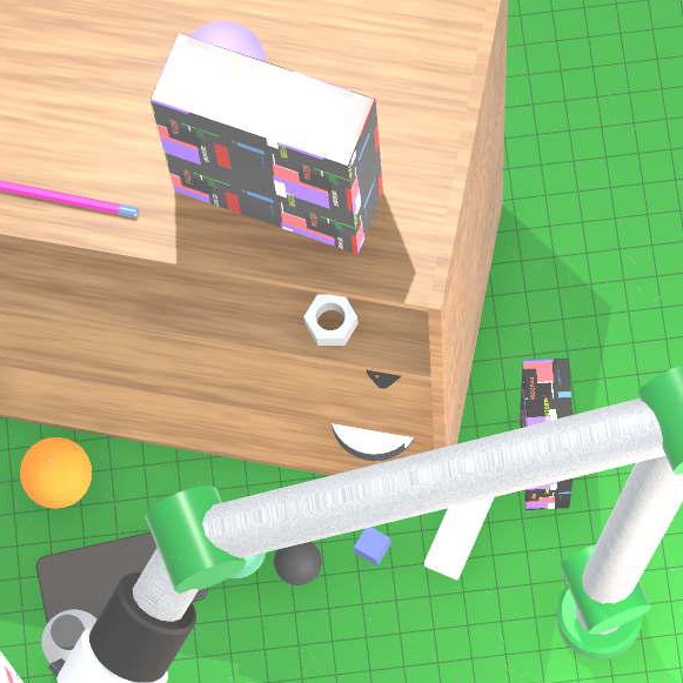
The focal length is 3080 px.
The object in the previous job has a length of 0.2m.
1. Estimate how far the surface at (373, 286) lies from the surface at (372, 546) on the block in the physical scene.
0.56m
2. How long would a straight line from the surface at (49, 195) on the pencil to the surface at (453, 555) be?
0.67m
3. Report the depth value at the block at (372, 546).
2.89m
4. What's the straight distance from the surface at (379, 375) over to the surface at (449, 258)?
0.39m
